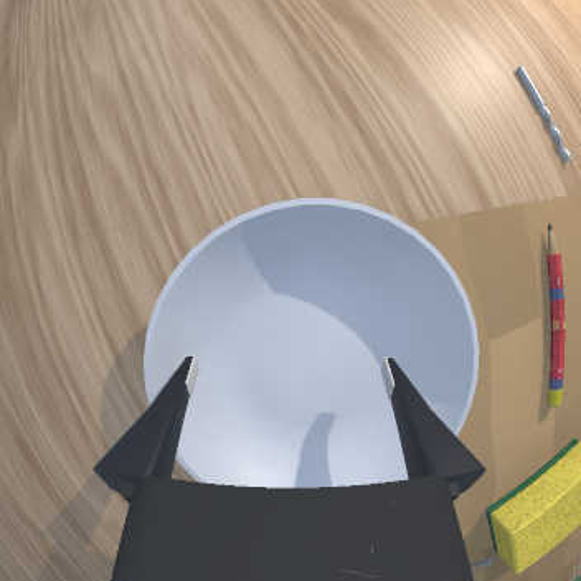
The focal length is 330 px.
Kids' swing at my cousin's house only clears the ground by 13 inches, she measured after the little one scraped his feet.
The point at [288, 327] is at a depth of 7 inches.
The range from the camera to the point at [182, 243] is 7 inches.
